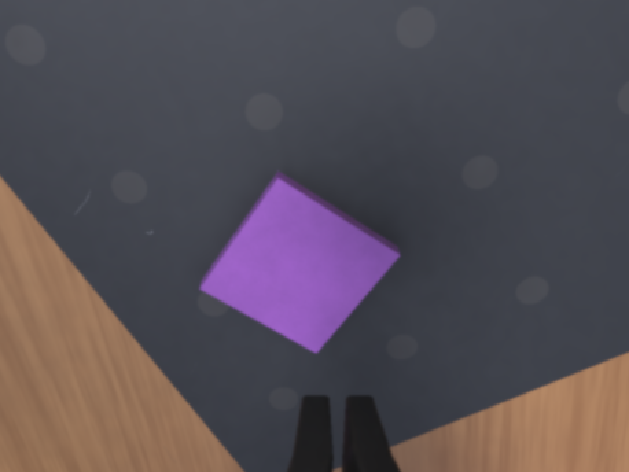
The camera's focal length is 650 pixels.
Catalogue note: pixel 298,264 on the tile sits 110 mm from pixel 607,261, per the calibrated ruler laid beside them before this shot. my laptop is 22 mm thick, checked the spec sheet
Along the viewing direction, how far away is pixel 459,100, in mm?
~205 mm
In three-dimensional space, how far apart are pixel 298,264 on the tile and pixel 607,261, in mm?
110 mm
